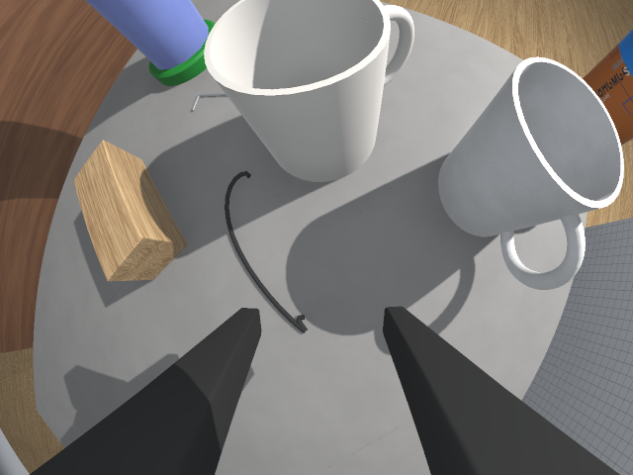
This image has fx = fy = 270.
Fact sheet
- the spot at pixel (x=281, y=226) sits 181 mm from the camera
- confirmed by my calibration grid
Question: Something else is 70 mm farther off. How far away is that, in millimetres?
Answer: That comes to 251 mm.

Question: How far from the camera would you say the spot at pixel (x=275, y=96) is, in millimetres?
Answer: 83 mm from the camera.

